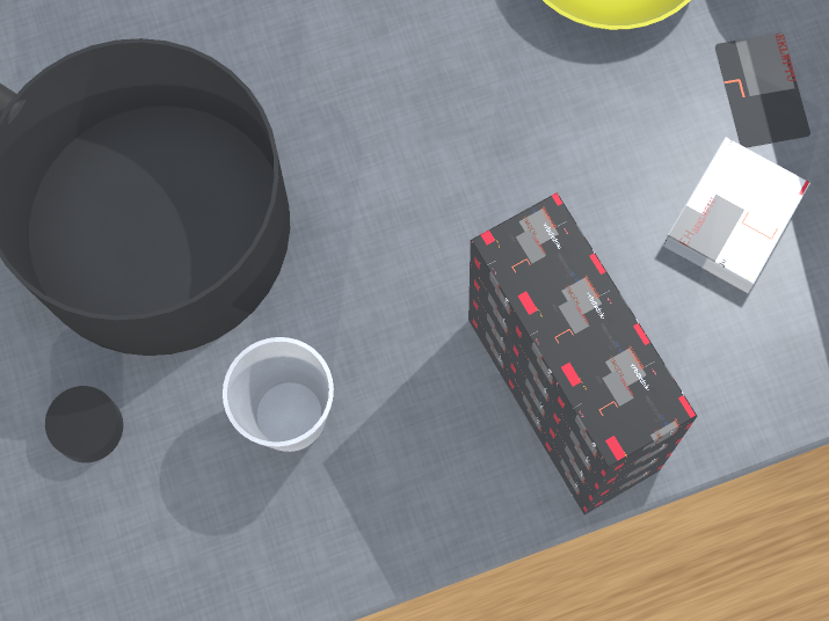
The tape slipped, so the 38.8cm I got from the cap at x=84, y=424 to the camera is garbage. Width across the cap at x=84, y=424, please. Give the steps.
Distance ≈ 116.8 cm
Endpoints: (56, 397), (110, 451)
Span in pixels = √((110 - 56)² + (451 - 397)²) = 76 px
Focal length ≈ 1690 px
Physical span = distance · span in pixels / focal length = 116.8 · 76 / 1690 = 5.3 cm
